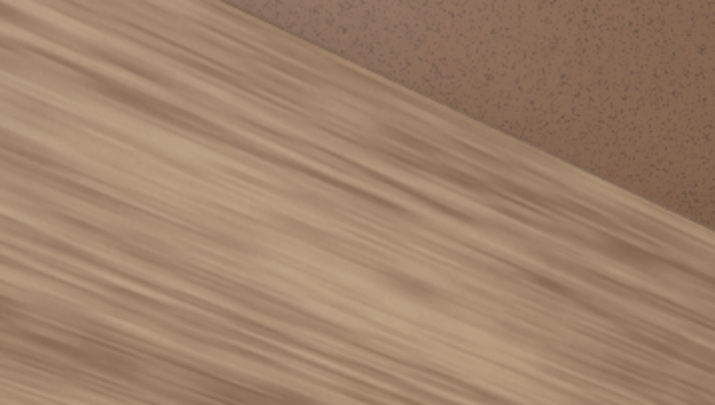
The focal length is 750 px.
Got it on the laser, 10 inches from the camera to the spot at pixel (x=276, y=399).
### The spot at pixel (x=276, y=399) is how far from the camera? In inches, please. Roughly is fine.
10

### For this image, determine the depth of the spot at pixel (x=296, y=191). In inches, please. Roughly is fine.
9

